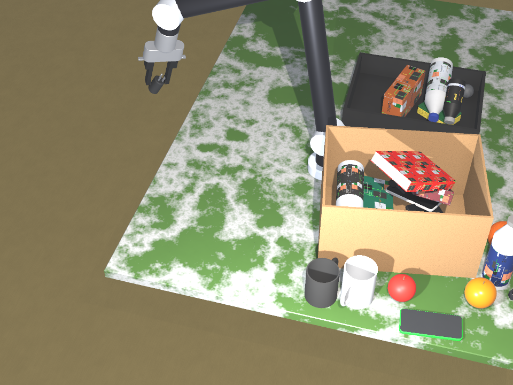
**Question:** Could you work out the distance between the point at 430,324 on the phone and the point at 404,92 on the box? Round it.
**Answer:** 79 centimetres.

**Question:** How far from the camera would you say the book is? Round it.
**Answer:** 198 centimetres.

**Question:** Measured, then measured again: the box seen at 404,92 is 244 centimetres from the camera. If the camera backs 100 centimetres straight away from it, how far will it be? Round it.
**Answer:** 344 centimetres.

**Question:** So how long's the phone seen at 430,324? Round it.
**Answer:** 15 centimetres.

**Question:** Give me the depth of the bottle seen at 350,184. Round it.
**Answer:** 208 centimetres.

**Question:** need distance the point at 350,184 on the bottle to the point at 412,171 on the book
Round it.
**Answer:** 17 centimetres.

